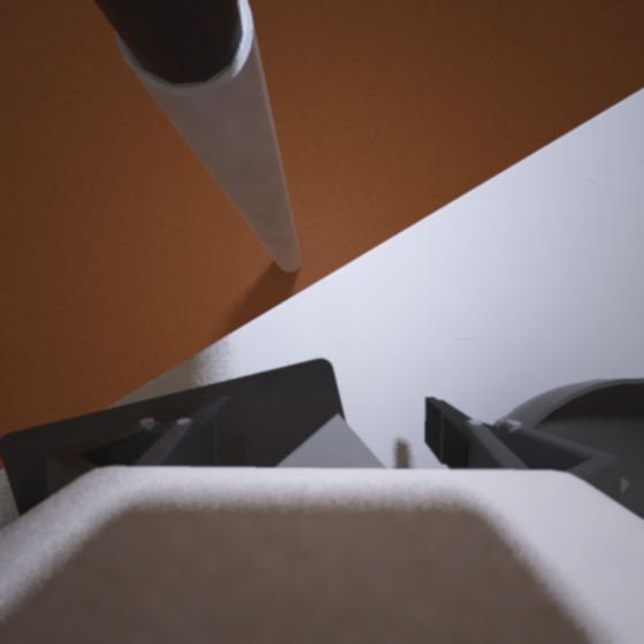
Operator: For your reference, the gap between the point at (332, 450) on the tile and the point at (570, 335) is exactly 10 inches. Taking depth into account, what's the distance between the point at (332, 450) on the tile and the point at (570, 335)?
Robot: 10 inches.
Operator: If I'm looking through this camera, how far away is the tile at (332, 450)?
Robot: Approx. 9.6 inches.
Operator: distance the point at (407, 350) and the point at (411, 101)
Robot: Approx. 55.9 inches.
